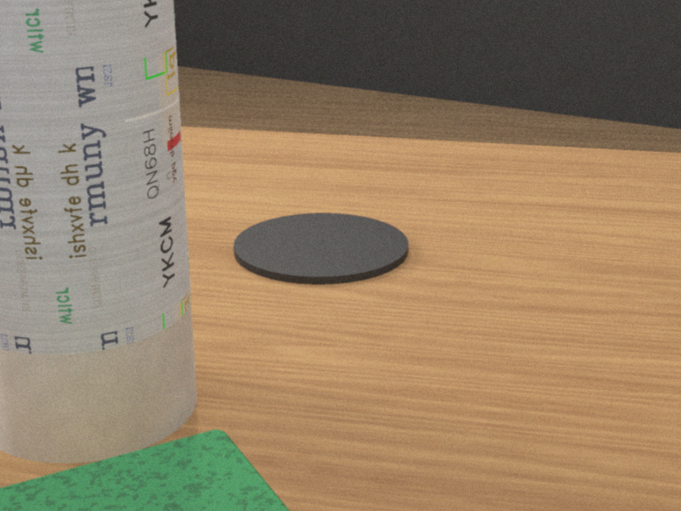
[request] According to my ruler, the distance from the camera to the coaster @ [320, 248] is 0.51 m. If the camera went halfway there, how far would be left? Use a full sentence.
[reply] Going by the figure you gave, it's 0.255 m.
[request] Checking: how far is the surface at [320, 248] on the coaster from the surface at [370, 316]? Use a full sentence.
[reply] A straight line from the surface at [320, 248] on the coaster to the surface at [370, 316] would be 0.073 m long.
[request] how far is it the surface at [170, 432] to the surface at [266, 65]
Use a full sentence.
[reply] From the surface at [170, 432] to the surface at [266, 65] it is 3.796 m.
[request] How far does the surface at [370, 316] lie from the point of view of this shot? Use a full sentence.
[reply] The camera sees the surface at [370, 316] at a depth of 0.448 m.
